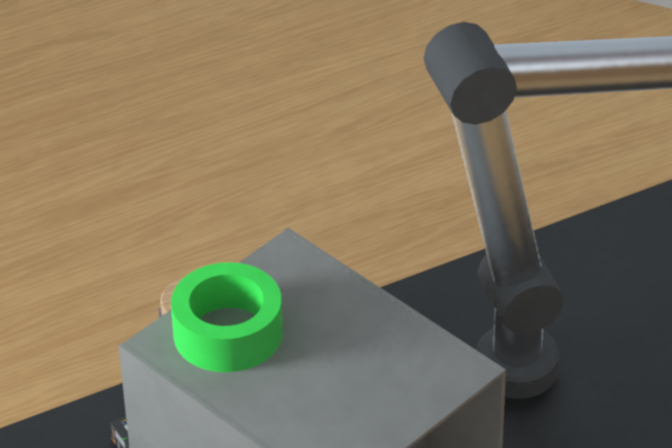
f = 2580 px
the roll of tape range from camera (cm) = 259
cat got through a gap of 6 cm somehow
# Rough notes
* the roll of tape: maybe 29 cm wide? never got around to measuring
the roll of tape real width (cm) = 11
